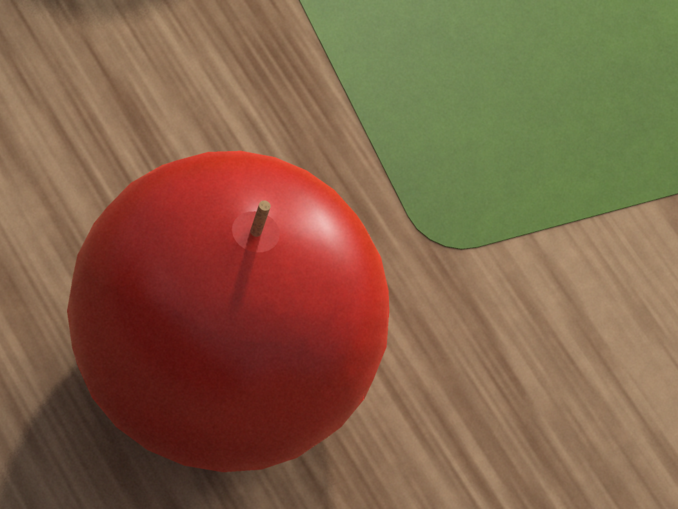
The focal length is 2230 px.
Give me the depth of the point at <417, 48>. 23.4 inches
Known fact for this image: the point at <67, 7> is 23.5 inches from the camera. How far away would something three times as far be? 70.5 inches
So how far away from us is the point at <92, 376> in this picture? 19.7 inches
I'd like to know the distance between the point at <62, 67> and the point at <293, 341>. 5.4 inches
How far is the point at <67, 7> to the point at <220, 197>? 5 inches
